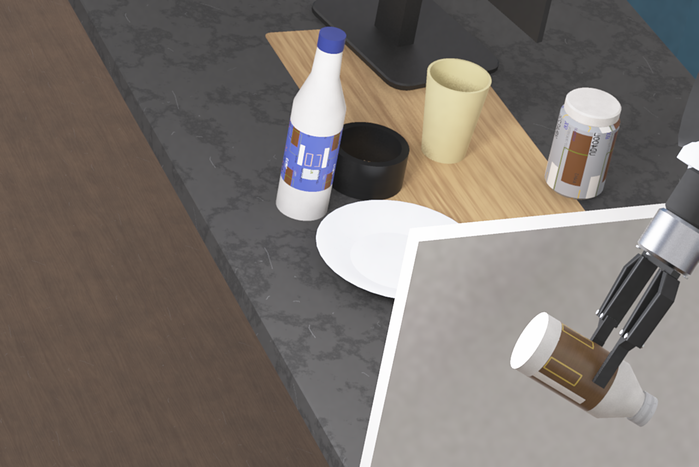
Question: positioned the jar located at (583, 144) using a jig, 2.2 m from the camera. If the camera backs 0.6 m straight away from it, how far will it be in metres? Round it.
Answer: 2.8 m

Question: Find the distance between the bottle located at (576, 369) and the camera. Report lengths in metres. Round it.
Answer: approximately 1.7 m

